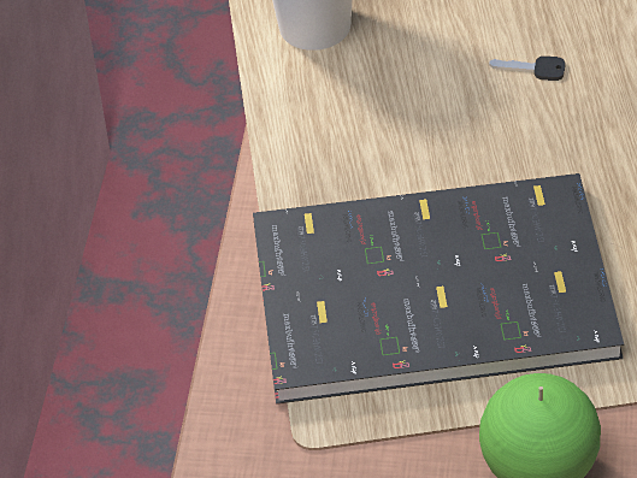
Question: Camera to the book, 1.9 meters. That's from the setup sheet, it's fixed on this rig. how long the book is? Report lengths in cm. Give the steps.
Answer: Depth: about 190.0 cm (from the question)
Edge pixels: (265, 308), (602, 266)
Size in the image = sqrt((602 - 265)^2 + (308 - 266)^2) = 340 px
Focal length: about 2350 px
Actual size = depth * size in the image / focal length = 190.0 * 340 / 2350 = 27.5 cm
